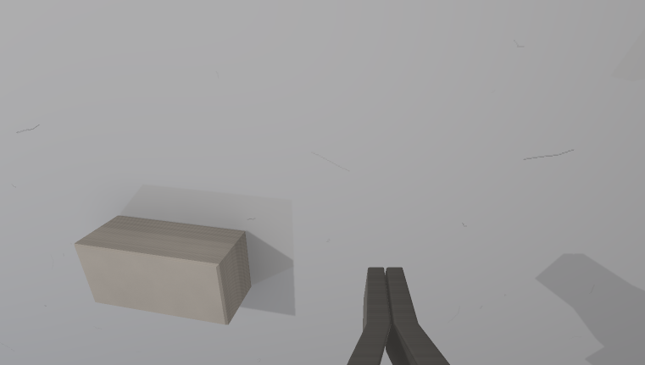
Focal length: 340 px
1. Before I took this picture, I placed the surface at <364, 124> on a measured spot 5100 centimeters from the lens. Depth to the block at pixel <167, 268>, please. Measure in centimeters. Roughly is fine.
23 centimeters.
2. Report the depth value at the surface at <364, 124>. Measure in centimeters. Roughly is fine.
About 20 centimeters, going by the photo. Is 5100 centimeters a typo?
